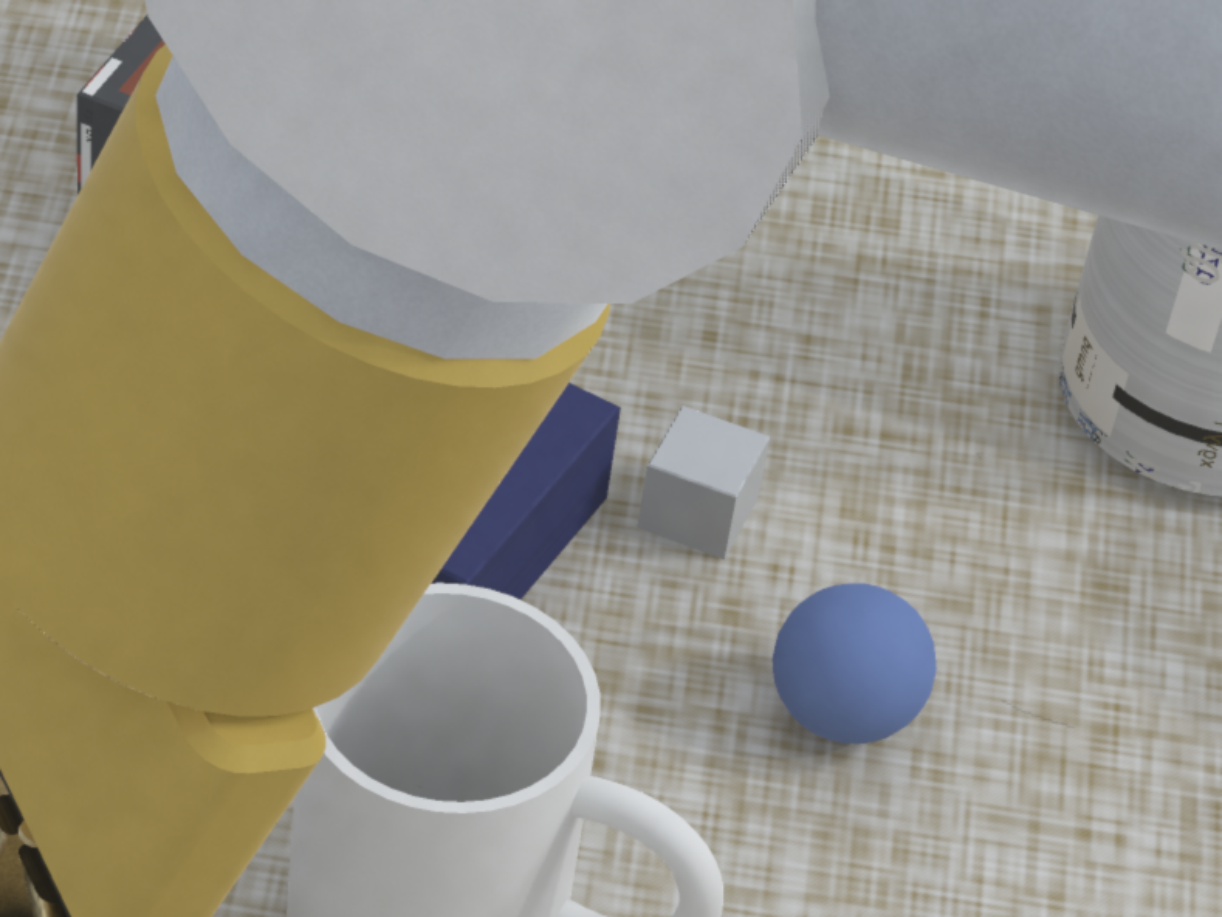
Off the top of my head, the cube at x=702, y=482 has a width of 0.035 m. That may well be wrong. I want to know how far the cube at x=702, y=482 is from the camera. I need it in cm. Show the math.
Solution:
True size ≈ 3.0 cm
Endpoints: (649, 462), (756, 501)
Size in the image = √((756 - 649)² + (501 - 462)²) = 114 px
Focal length ≈ 3740 px
Depth = focal length · true size / size in the image = 3740 · 3.0 / 114 = 98.4 cm
